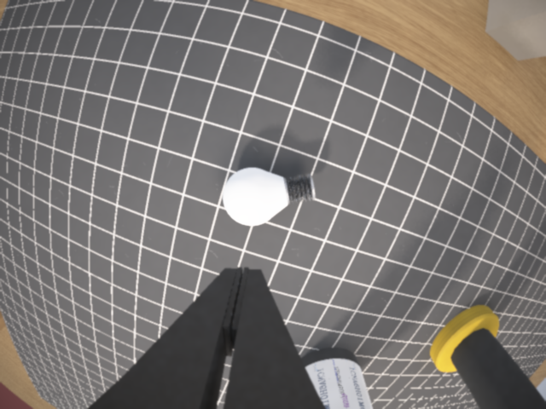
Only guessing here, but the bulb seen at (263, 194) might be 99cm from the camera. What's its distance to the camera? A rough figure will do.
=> 15cm
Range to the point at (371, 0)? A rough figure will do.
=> 78cm
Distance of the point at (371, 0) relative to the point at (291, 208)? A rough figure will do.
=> 108cm
